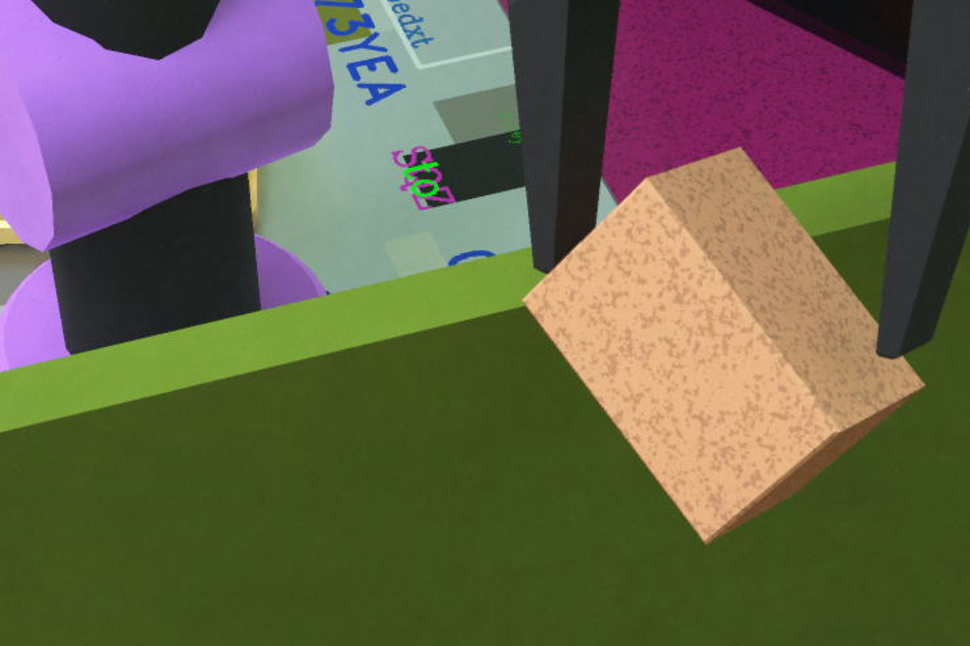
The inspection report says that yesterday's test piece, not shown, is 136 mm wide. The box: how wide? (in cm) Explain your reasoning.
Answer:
Depth ≈ 56.4 cm
Endpoints: (612, 419), (823, 255)
Apparent span = √((823 - 612)² + (419 - 255)²) = 267 px
Focal length ≈ 2640 px
Actual span = depth × apparent span / focal length = 56.4 × 267 / 2640 = 5.7 cm
